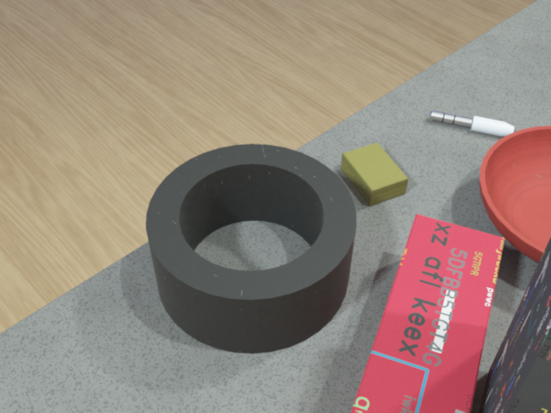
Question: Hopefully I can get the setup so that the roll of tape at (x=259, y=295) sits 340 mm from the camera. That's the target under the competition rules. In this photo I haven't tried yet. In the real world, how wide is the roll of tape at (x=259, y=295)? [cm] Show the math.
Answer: Depth ≈ 34.3 cm
Opposite edges: (154, 268), (356, 227)
Apparent size = √((356 - 154)² + (268 - 227)²) = 206 px
Focal length ≈ 670 px
Physical size = depth × apparent size / focal length = 34.3 × 206 / 670 = 10.5 cm
